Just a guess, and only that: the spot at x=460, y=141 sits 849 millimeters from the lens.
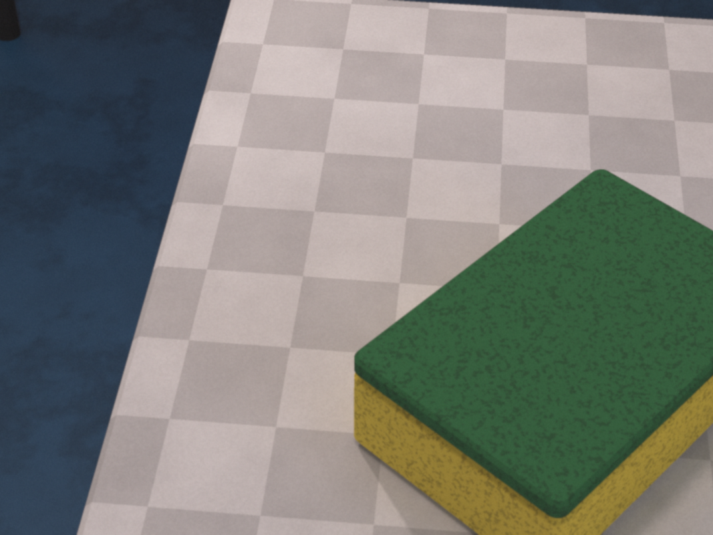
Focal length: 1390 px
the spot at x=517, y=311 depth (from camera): 354 millimeters
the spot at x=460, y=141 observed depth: 455 millimeters
